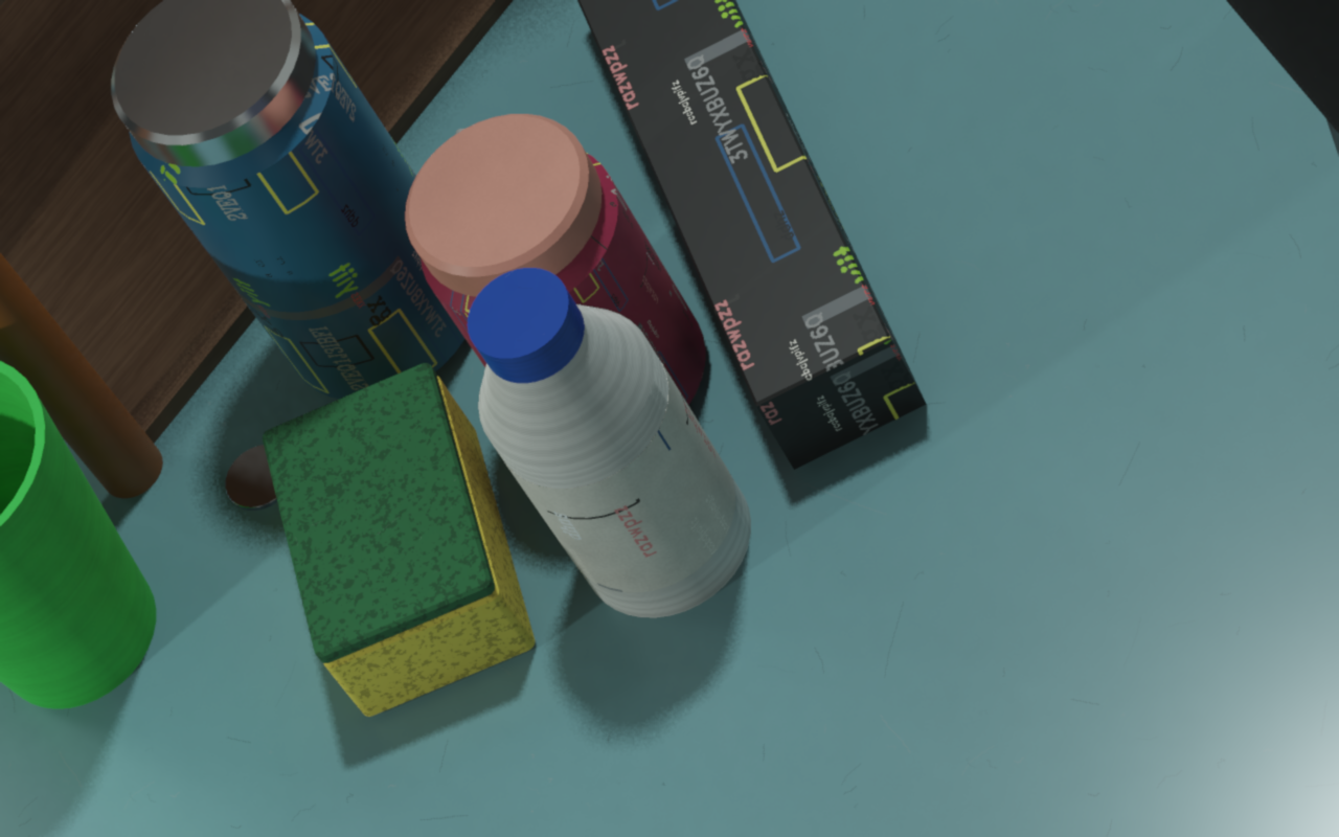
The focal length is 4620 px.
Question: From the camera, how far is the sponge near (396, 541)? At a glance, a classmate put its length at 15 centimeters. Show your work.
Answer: True span ~ 9.4 cm
Endpoints: (353, 394), (436, 689)
Apparent span = sqrt((436 - 353)**2 + (689 - 394)**2) = 306 px
Distance from the camera = focal length * true span / apparent span = 4620 * 9.4 / 306 = 141.9 cm
